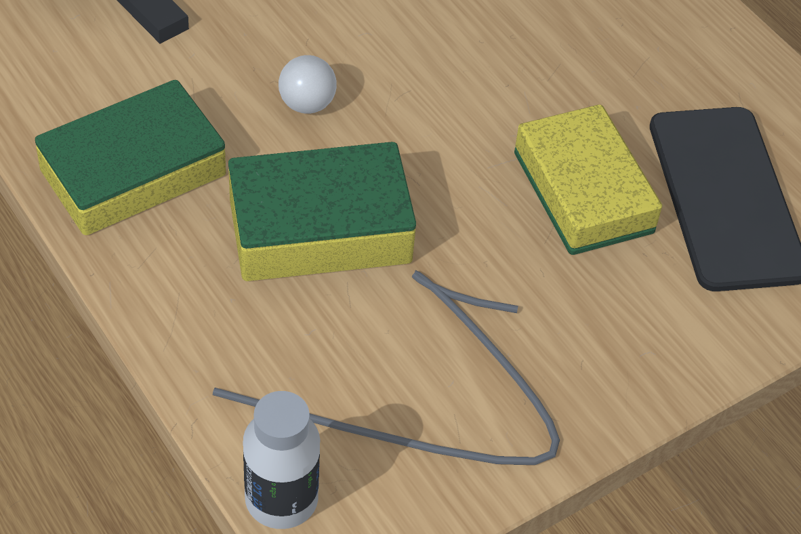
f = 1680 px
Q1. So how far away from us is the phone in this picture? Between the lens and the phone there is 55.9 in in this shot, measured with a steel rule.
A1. 55.9 in.

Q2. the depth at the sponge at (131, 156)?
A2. 54.9 in.

